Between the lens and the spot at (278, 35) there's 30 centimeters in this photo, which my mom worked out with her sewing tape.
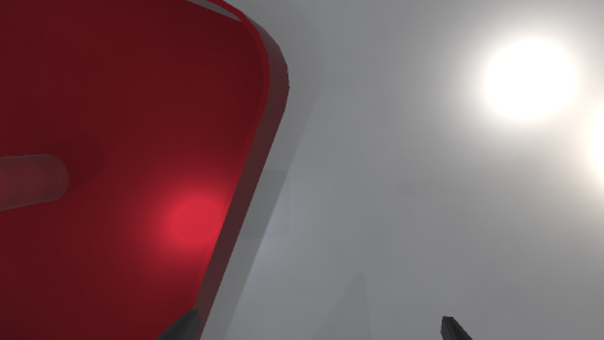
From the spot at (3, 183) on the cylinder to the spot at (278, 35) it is 21 centimeters.
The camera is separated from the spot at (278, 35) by 30 centimeters.
